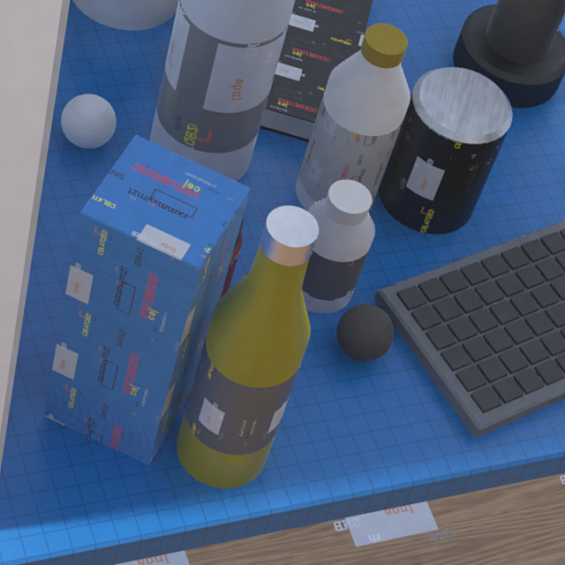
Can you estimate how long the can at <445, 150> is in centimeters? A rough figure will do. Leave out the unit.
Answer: 13
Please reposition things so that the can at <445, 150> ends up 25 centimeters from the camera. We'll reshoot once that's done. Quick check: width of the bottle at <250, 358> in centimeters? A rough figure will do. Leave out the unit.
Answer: 6
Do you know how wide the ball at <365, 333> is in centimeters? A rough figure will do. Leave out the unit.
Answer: 4
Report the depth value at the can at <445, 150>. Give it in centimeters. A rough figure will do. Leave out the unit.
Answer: 127
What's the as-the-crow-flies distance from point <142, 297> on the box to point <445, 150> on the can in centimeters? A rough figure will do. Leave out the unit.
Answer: 31
